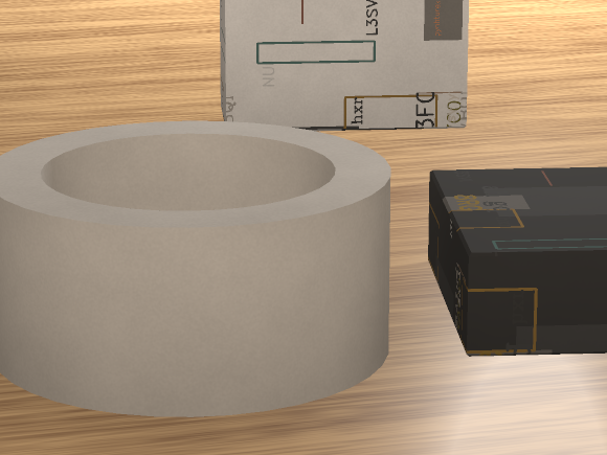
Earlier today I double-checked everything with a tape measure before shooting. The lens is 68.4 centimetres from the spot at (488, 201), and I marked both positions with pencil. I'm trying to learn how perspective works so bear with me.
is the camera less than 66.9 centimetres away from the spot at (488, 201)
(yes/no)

No.

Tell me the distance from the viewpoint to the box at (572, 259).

63.8 centimetres.

